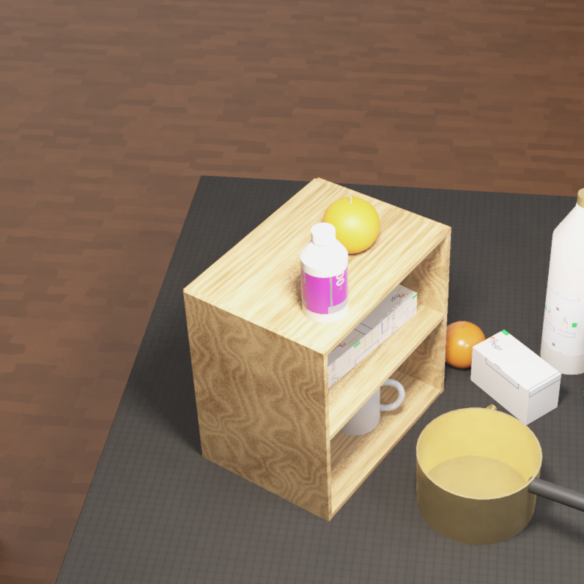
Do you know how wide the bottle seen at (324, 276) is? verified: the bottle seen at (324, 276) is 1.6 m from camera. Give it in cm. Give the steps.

Distance from the camera ~ 160.0 cm, as given
Opposite edges: (301, 273), (347, 272)
Size in the image = sqrt((347 - 301)**2 + (273 - 272)**2) = 46 px
Focal length ~ 1330 px
True size = distance from the camera * size in the image / focal length = 160.0 * 46 / 1330 = 5.5 cm
